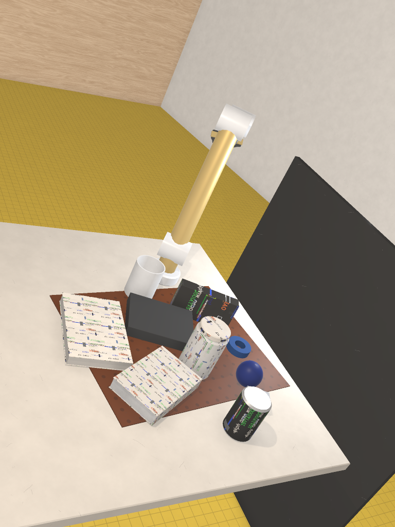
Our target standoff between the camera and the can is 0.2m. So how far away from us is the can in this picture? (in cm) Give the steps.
Actual span ≈ 7.1 cm
Opposite edges: (233, 405), (260, 423)
Span in the image = √((260 − 233)² + (423 − 405)²) = 32 px
Focal length ≈ 560 px
Distance from the camera = focal length × actual span ÷ span in the image = 560 × 7.1 ÷ 32 = 124.2 cm
